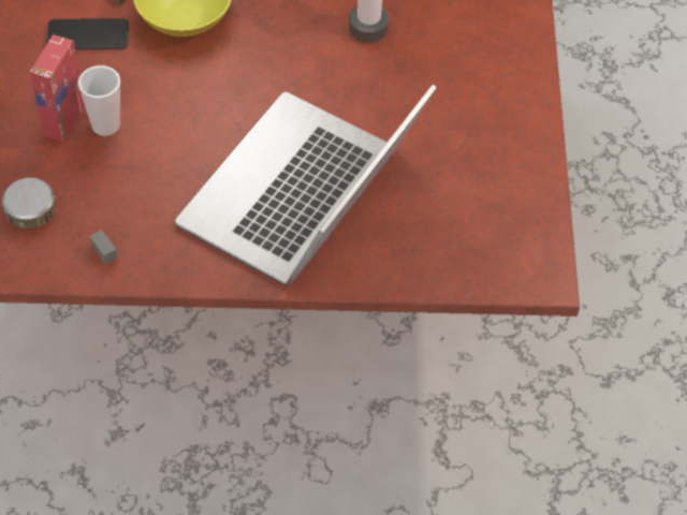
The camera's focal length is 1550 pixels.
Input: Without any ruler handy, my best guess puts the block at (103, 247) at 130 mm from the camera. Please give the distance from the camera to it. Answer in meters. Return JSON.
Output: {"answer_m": 2.5}
